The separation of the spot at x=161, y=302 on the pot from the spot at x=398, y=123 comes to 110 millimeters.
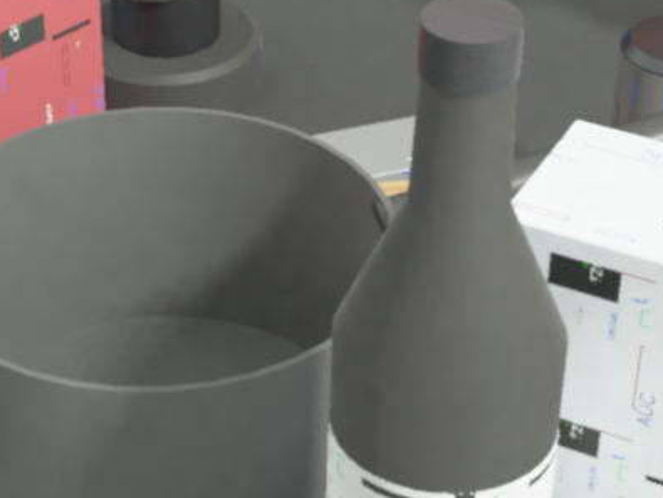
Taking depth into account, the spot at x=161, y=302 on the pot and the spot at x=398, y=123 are 110 millimeters apart.
